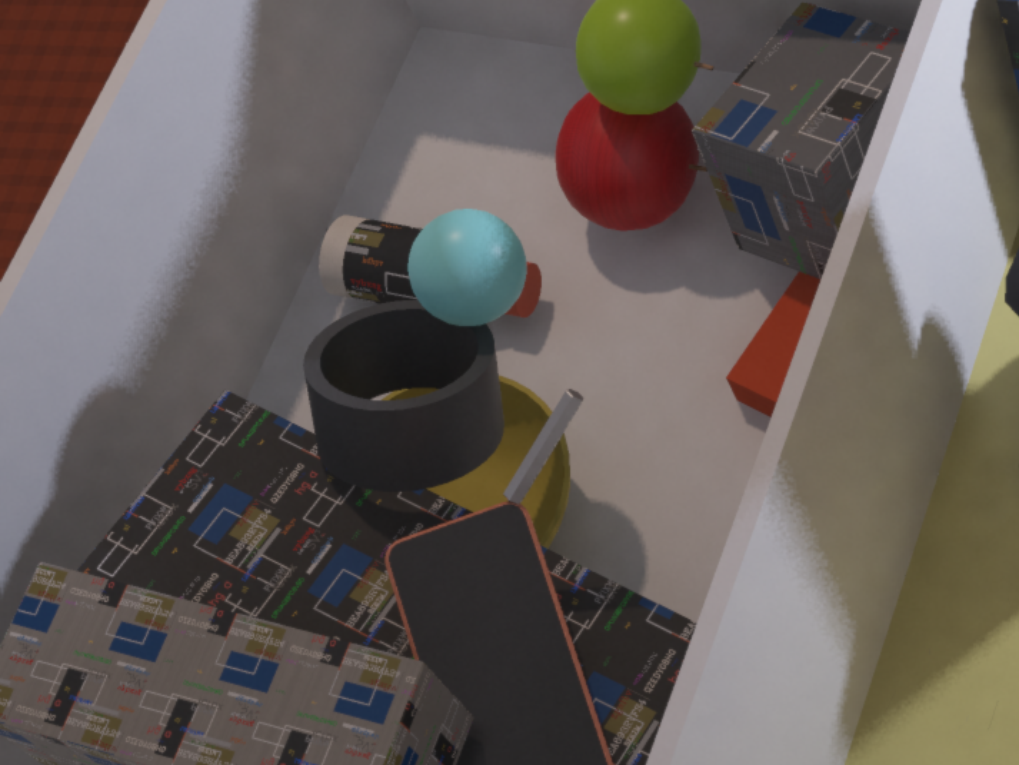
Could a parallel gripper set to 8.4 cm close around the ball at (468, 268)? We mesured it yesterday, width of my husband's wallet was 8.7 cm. Yep
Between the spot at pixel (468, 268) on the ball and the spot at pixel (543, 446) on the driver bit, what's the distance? ~9.9 cm
